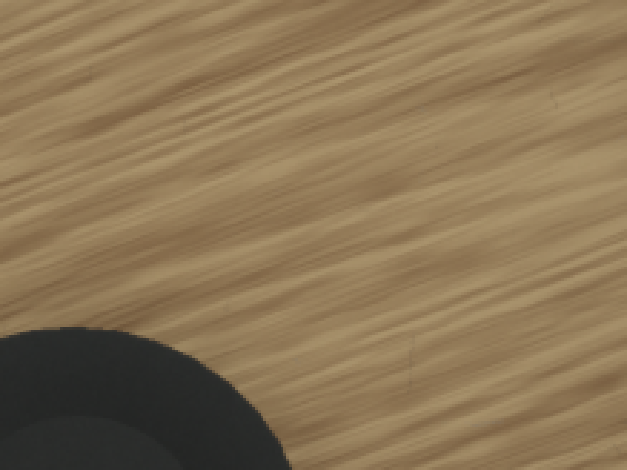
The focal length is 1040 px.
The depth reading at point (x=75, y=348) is 32 centimetres.
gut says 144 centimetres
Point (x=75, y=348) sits 32 centimetres from the camera.
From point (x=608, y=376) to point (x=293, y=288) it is 11 centimetres.
